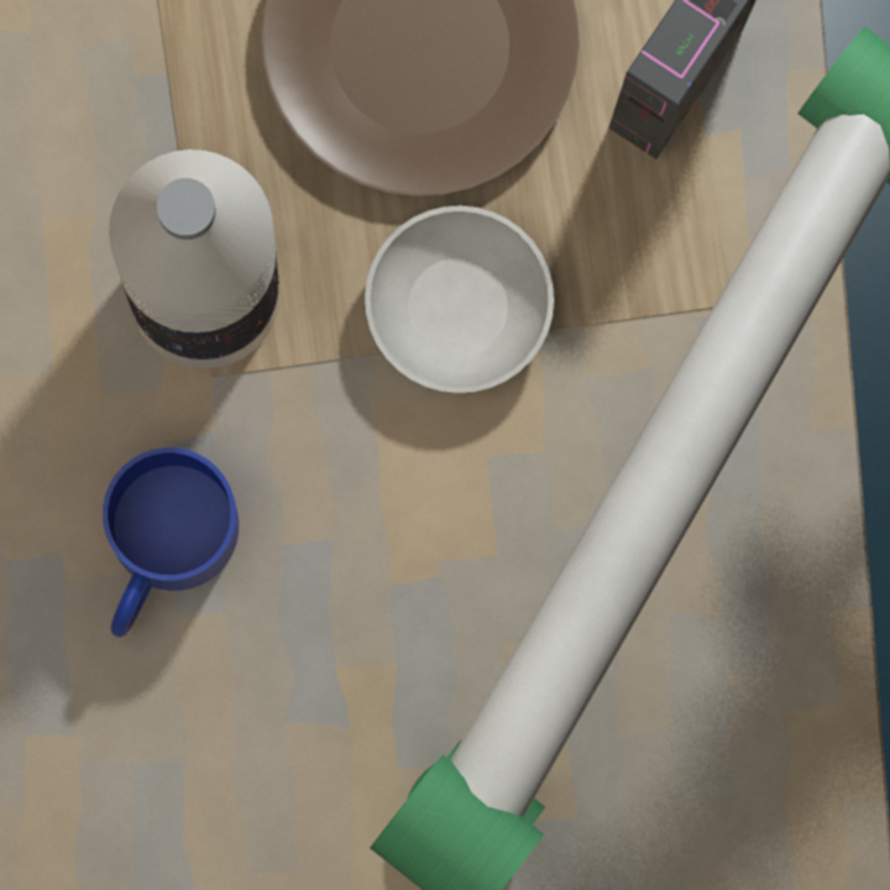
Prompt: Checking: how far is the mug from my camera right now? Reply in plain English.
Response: In camera coordinates, the mug has a depth of 2.53 m.

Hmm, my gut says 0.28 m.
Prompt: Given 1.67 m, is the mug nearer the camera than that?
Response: no

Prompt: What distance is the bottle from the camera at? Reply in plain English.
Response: In camera coordinates, the bottle has a depth of 2.27 m.

